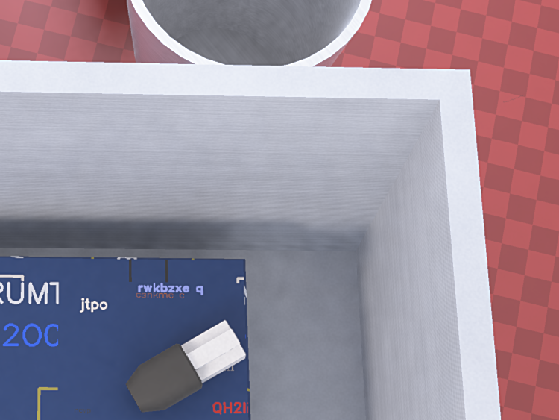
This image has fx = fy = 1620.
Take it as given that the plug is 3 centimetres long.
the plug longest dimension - 3 centimetres
